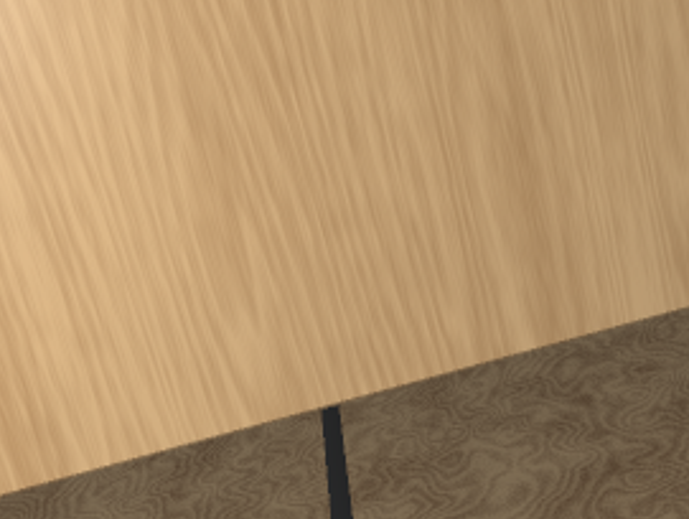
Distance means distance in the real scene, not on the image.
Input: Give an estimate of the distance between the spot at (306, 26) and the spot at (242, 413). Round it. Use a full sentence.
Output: The vector from the spot at (306, 26) to the spot at (242, 413) has a length of 6 inches.
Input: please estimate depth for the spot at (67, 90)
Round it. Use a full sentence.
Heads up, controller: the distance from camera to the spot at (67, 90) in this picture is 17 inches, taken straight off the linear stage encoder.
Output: Seen from the camera, the spot at (67, 90) lies at a depth of 17 inches.
